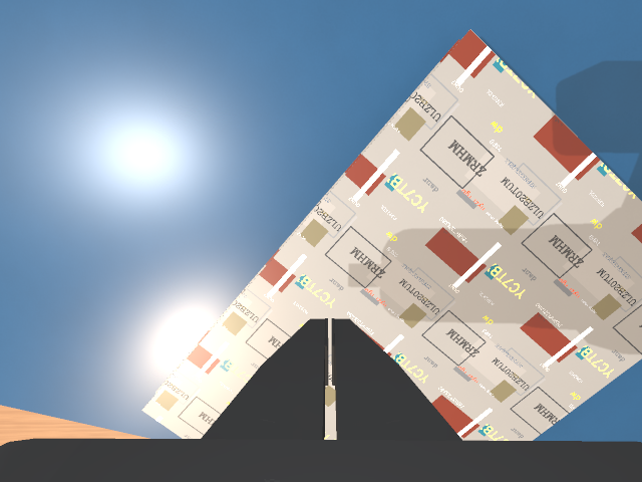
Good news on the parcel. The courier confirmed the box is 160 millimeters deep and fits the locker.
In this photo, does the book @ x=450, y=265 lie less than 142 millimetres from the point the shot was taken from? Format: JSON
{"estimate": false}
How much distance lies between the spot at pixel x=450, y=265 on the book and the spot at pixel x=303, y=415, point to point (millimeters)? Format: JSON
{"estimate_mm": 120}
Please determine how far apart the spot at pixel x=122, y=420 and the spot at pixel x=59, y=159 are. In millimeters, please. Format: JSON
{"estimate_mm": 160}
